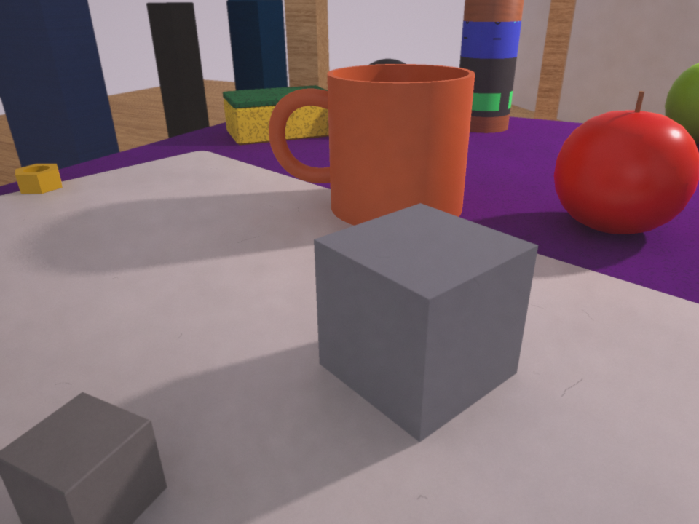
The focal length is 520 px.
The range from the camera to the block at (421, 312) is 13.7 centimetres.
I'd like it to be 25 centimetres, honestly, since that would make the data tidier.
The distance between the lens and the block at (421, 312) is 13.7 centimetres.
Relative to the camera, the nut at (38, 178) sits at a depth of 35.4 centimetres.
